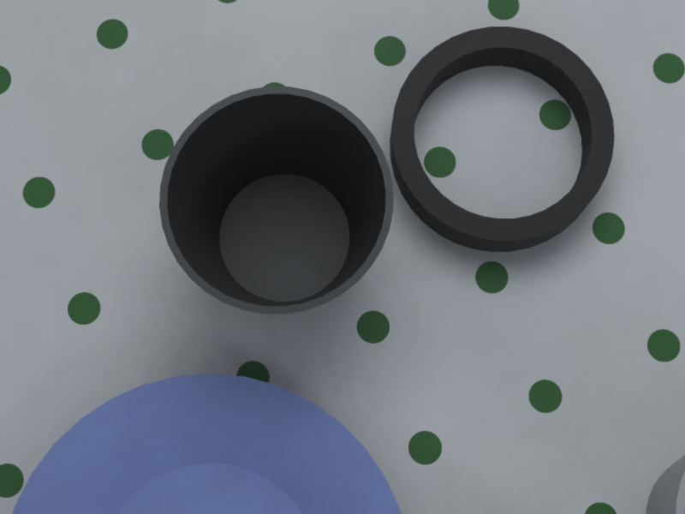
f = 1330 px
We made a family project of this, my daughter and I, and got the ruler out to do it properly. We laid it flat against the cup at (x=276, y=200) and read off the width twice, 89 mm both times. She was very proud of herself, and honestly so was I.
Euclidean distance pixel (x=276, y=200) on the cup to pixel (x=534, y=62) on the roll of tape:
128 mm
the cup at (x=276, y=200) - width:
89 mm
